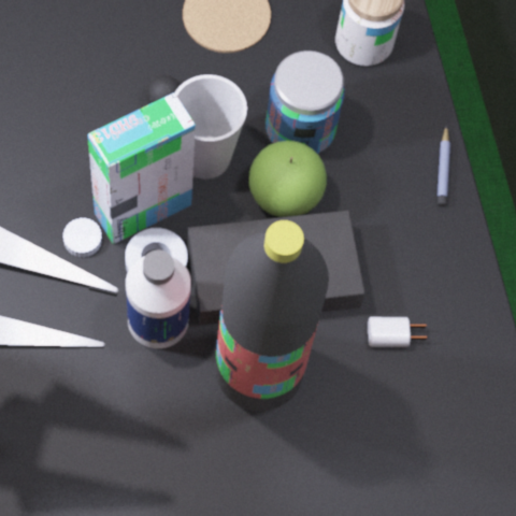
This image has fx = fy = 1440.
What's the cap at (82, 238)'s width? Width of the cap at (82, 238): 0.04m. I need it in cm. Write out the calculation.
Physical size = 4.0 cm (from the question)
There's nothing to calculate: the width is 4.0 cm.
